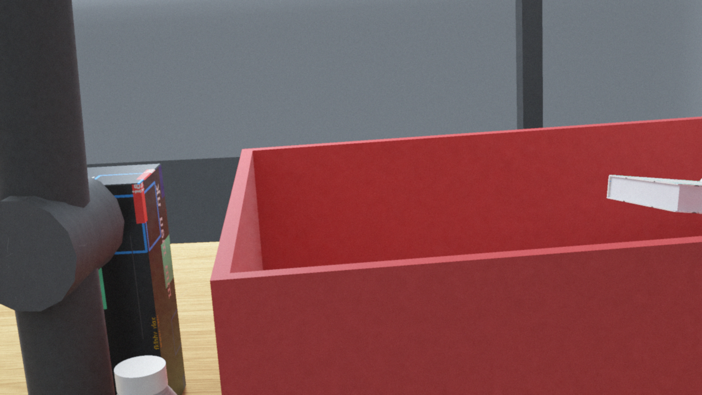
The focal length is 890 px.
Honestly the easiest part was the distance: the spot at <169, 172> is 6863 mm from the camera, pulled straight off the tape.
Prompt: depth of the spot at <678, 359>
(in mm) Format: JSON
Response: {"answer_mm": 749}

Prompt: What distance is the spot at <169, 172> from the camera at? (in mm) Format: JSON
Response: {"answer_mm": 6863}

